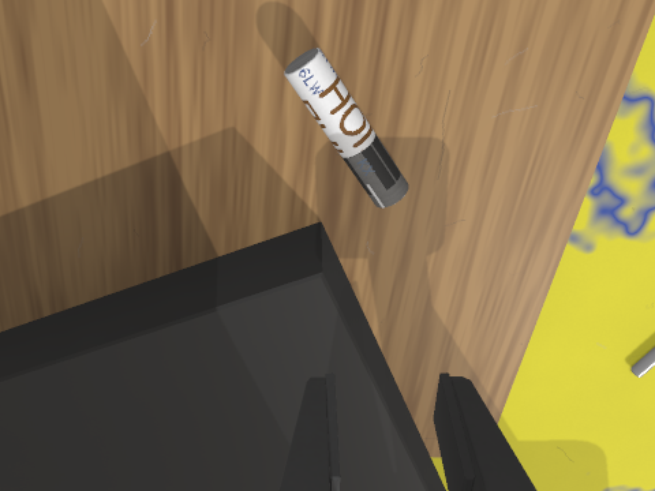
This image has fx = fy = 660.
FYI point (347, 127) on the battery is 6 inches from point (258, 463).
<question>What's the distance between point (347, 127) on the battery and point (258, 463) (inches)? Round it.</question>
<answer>6 inches</answer>
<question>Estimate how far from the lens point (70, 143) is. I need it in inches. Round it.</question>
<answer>That's 9 inches.</answer>
